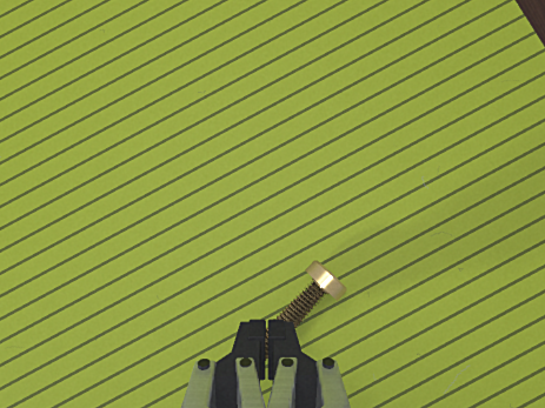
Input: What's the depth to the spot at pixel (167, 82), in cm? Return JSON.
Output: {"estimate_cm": 20.9}
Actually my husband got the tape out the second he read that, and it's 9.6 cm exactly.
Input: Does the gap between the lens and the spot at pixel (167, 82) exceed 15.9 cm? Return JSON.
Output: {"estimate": false}
